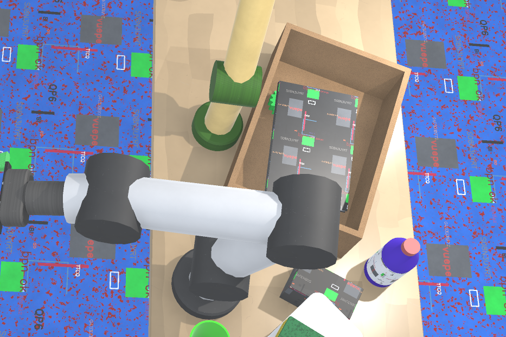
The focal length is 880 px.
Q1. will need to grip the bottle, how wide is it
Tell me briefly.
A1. About 6 centimeters across.

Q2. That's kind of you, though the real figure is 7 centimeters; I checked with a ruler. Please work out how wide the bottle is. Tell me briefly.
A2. 7 centimeters

